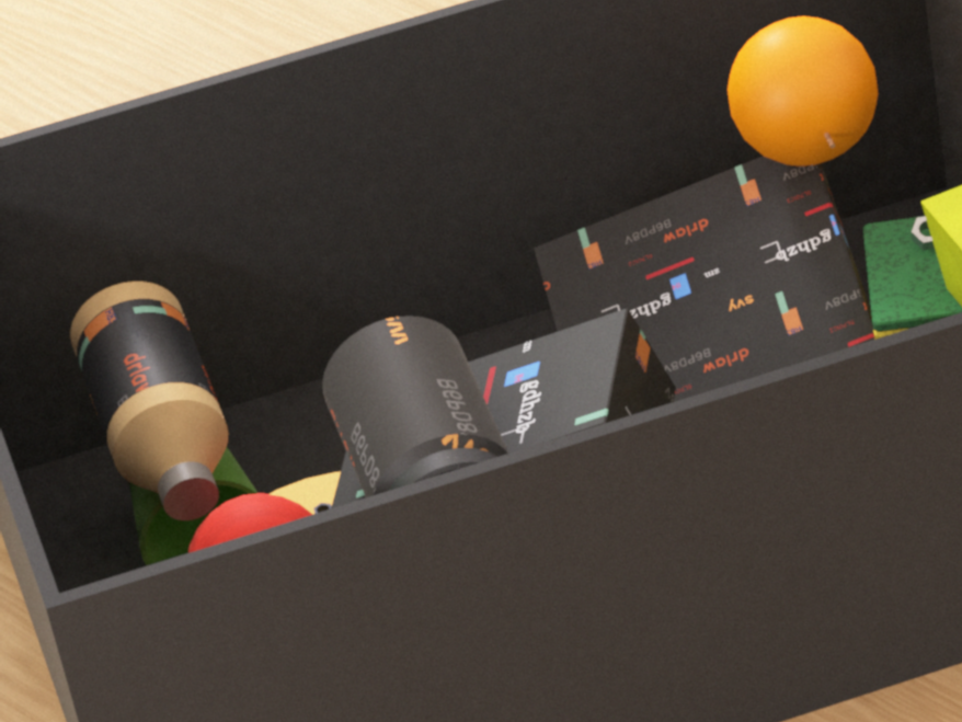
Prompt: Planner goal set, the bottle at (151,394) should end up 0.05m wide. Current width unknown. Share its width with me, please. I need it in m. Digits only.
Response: 0.06

